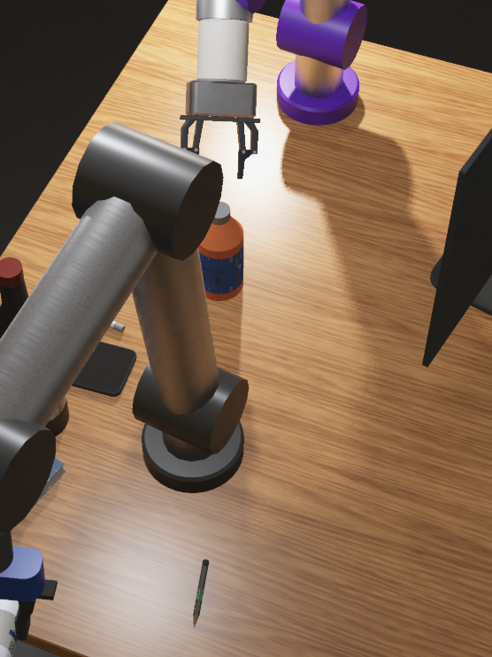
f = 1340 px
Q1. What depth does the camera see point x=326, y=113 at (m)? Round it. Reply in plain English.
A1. The camera is separated from point x=326, y=113 by 2 m.

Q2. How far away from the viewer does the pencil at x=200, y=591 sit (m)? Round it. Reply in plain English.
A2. Relative to the camera, the pencil at x=200, y=591 sits at a depth of 1.6 m.

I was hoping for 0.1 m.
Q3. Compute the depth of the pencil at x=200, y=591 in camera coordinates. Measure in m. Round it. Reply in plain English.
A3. The camera is separated from the pencil at x=200, y=591 by 1.6 m.

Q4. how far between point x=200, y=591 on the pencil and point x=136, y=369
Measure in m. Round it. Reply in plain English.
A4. The Euclidean distance from point x=200, y=591 on the pencil to point x=136, y=369 measures 0.3 m.

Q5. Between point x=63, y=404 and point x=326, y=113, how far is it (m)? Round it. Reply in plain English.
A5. The segment joining point x=326, y=113 and point x=63, y=404 has a length of 0.6 m.

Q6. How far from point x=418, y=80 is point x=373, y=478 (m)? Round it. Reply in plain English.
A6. In the real scene, point x=373, y=478 and point x=418, y=80 are separated by 0.7 m, point to point.

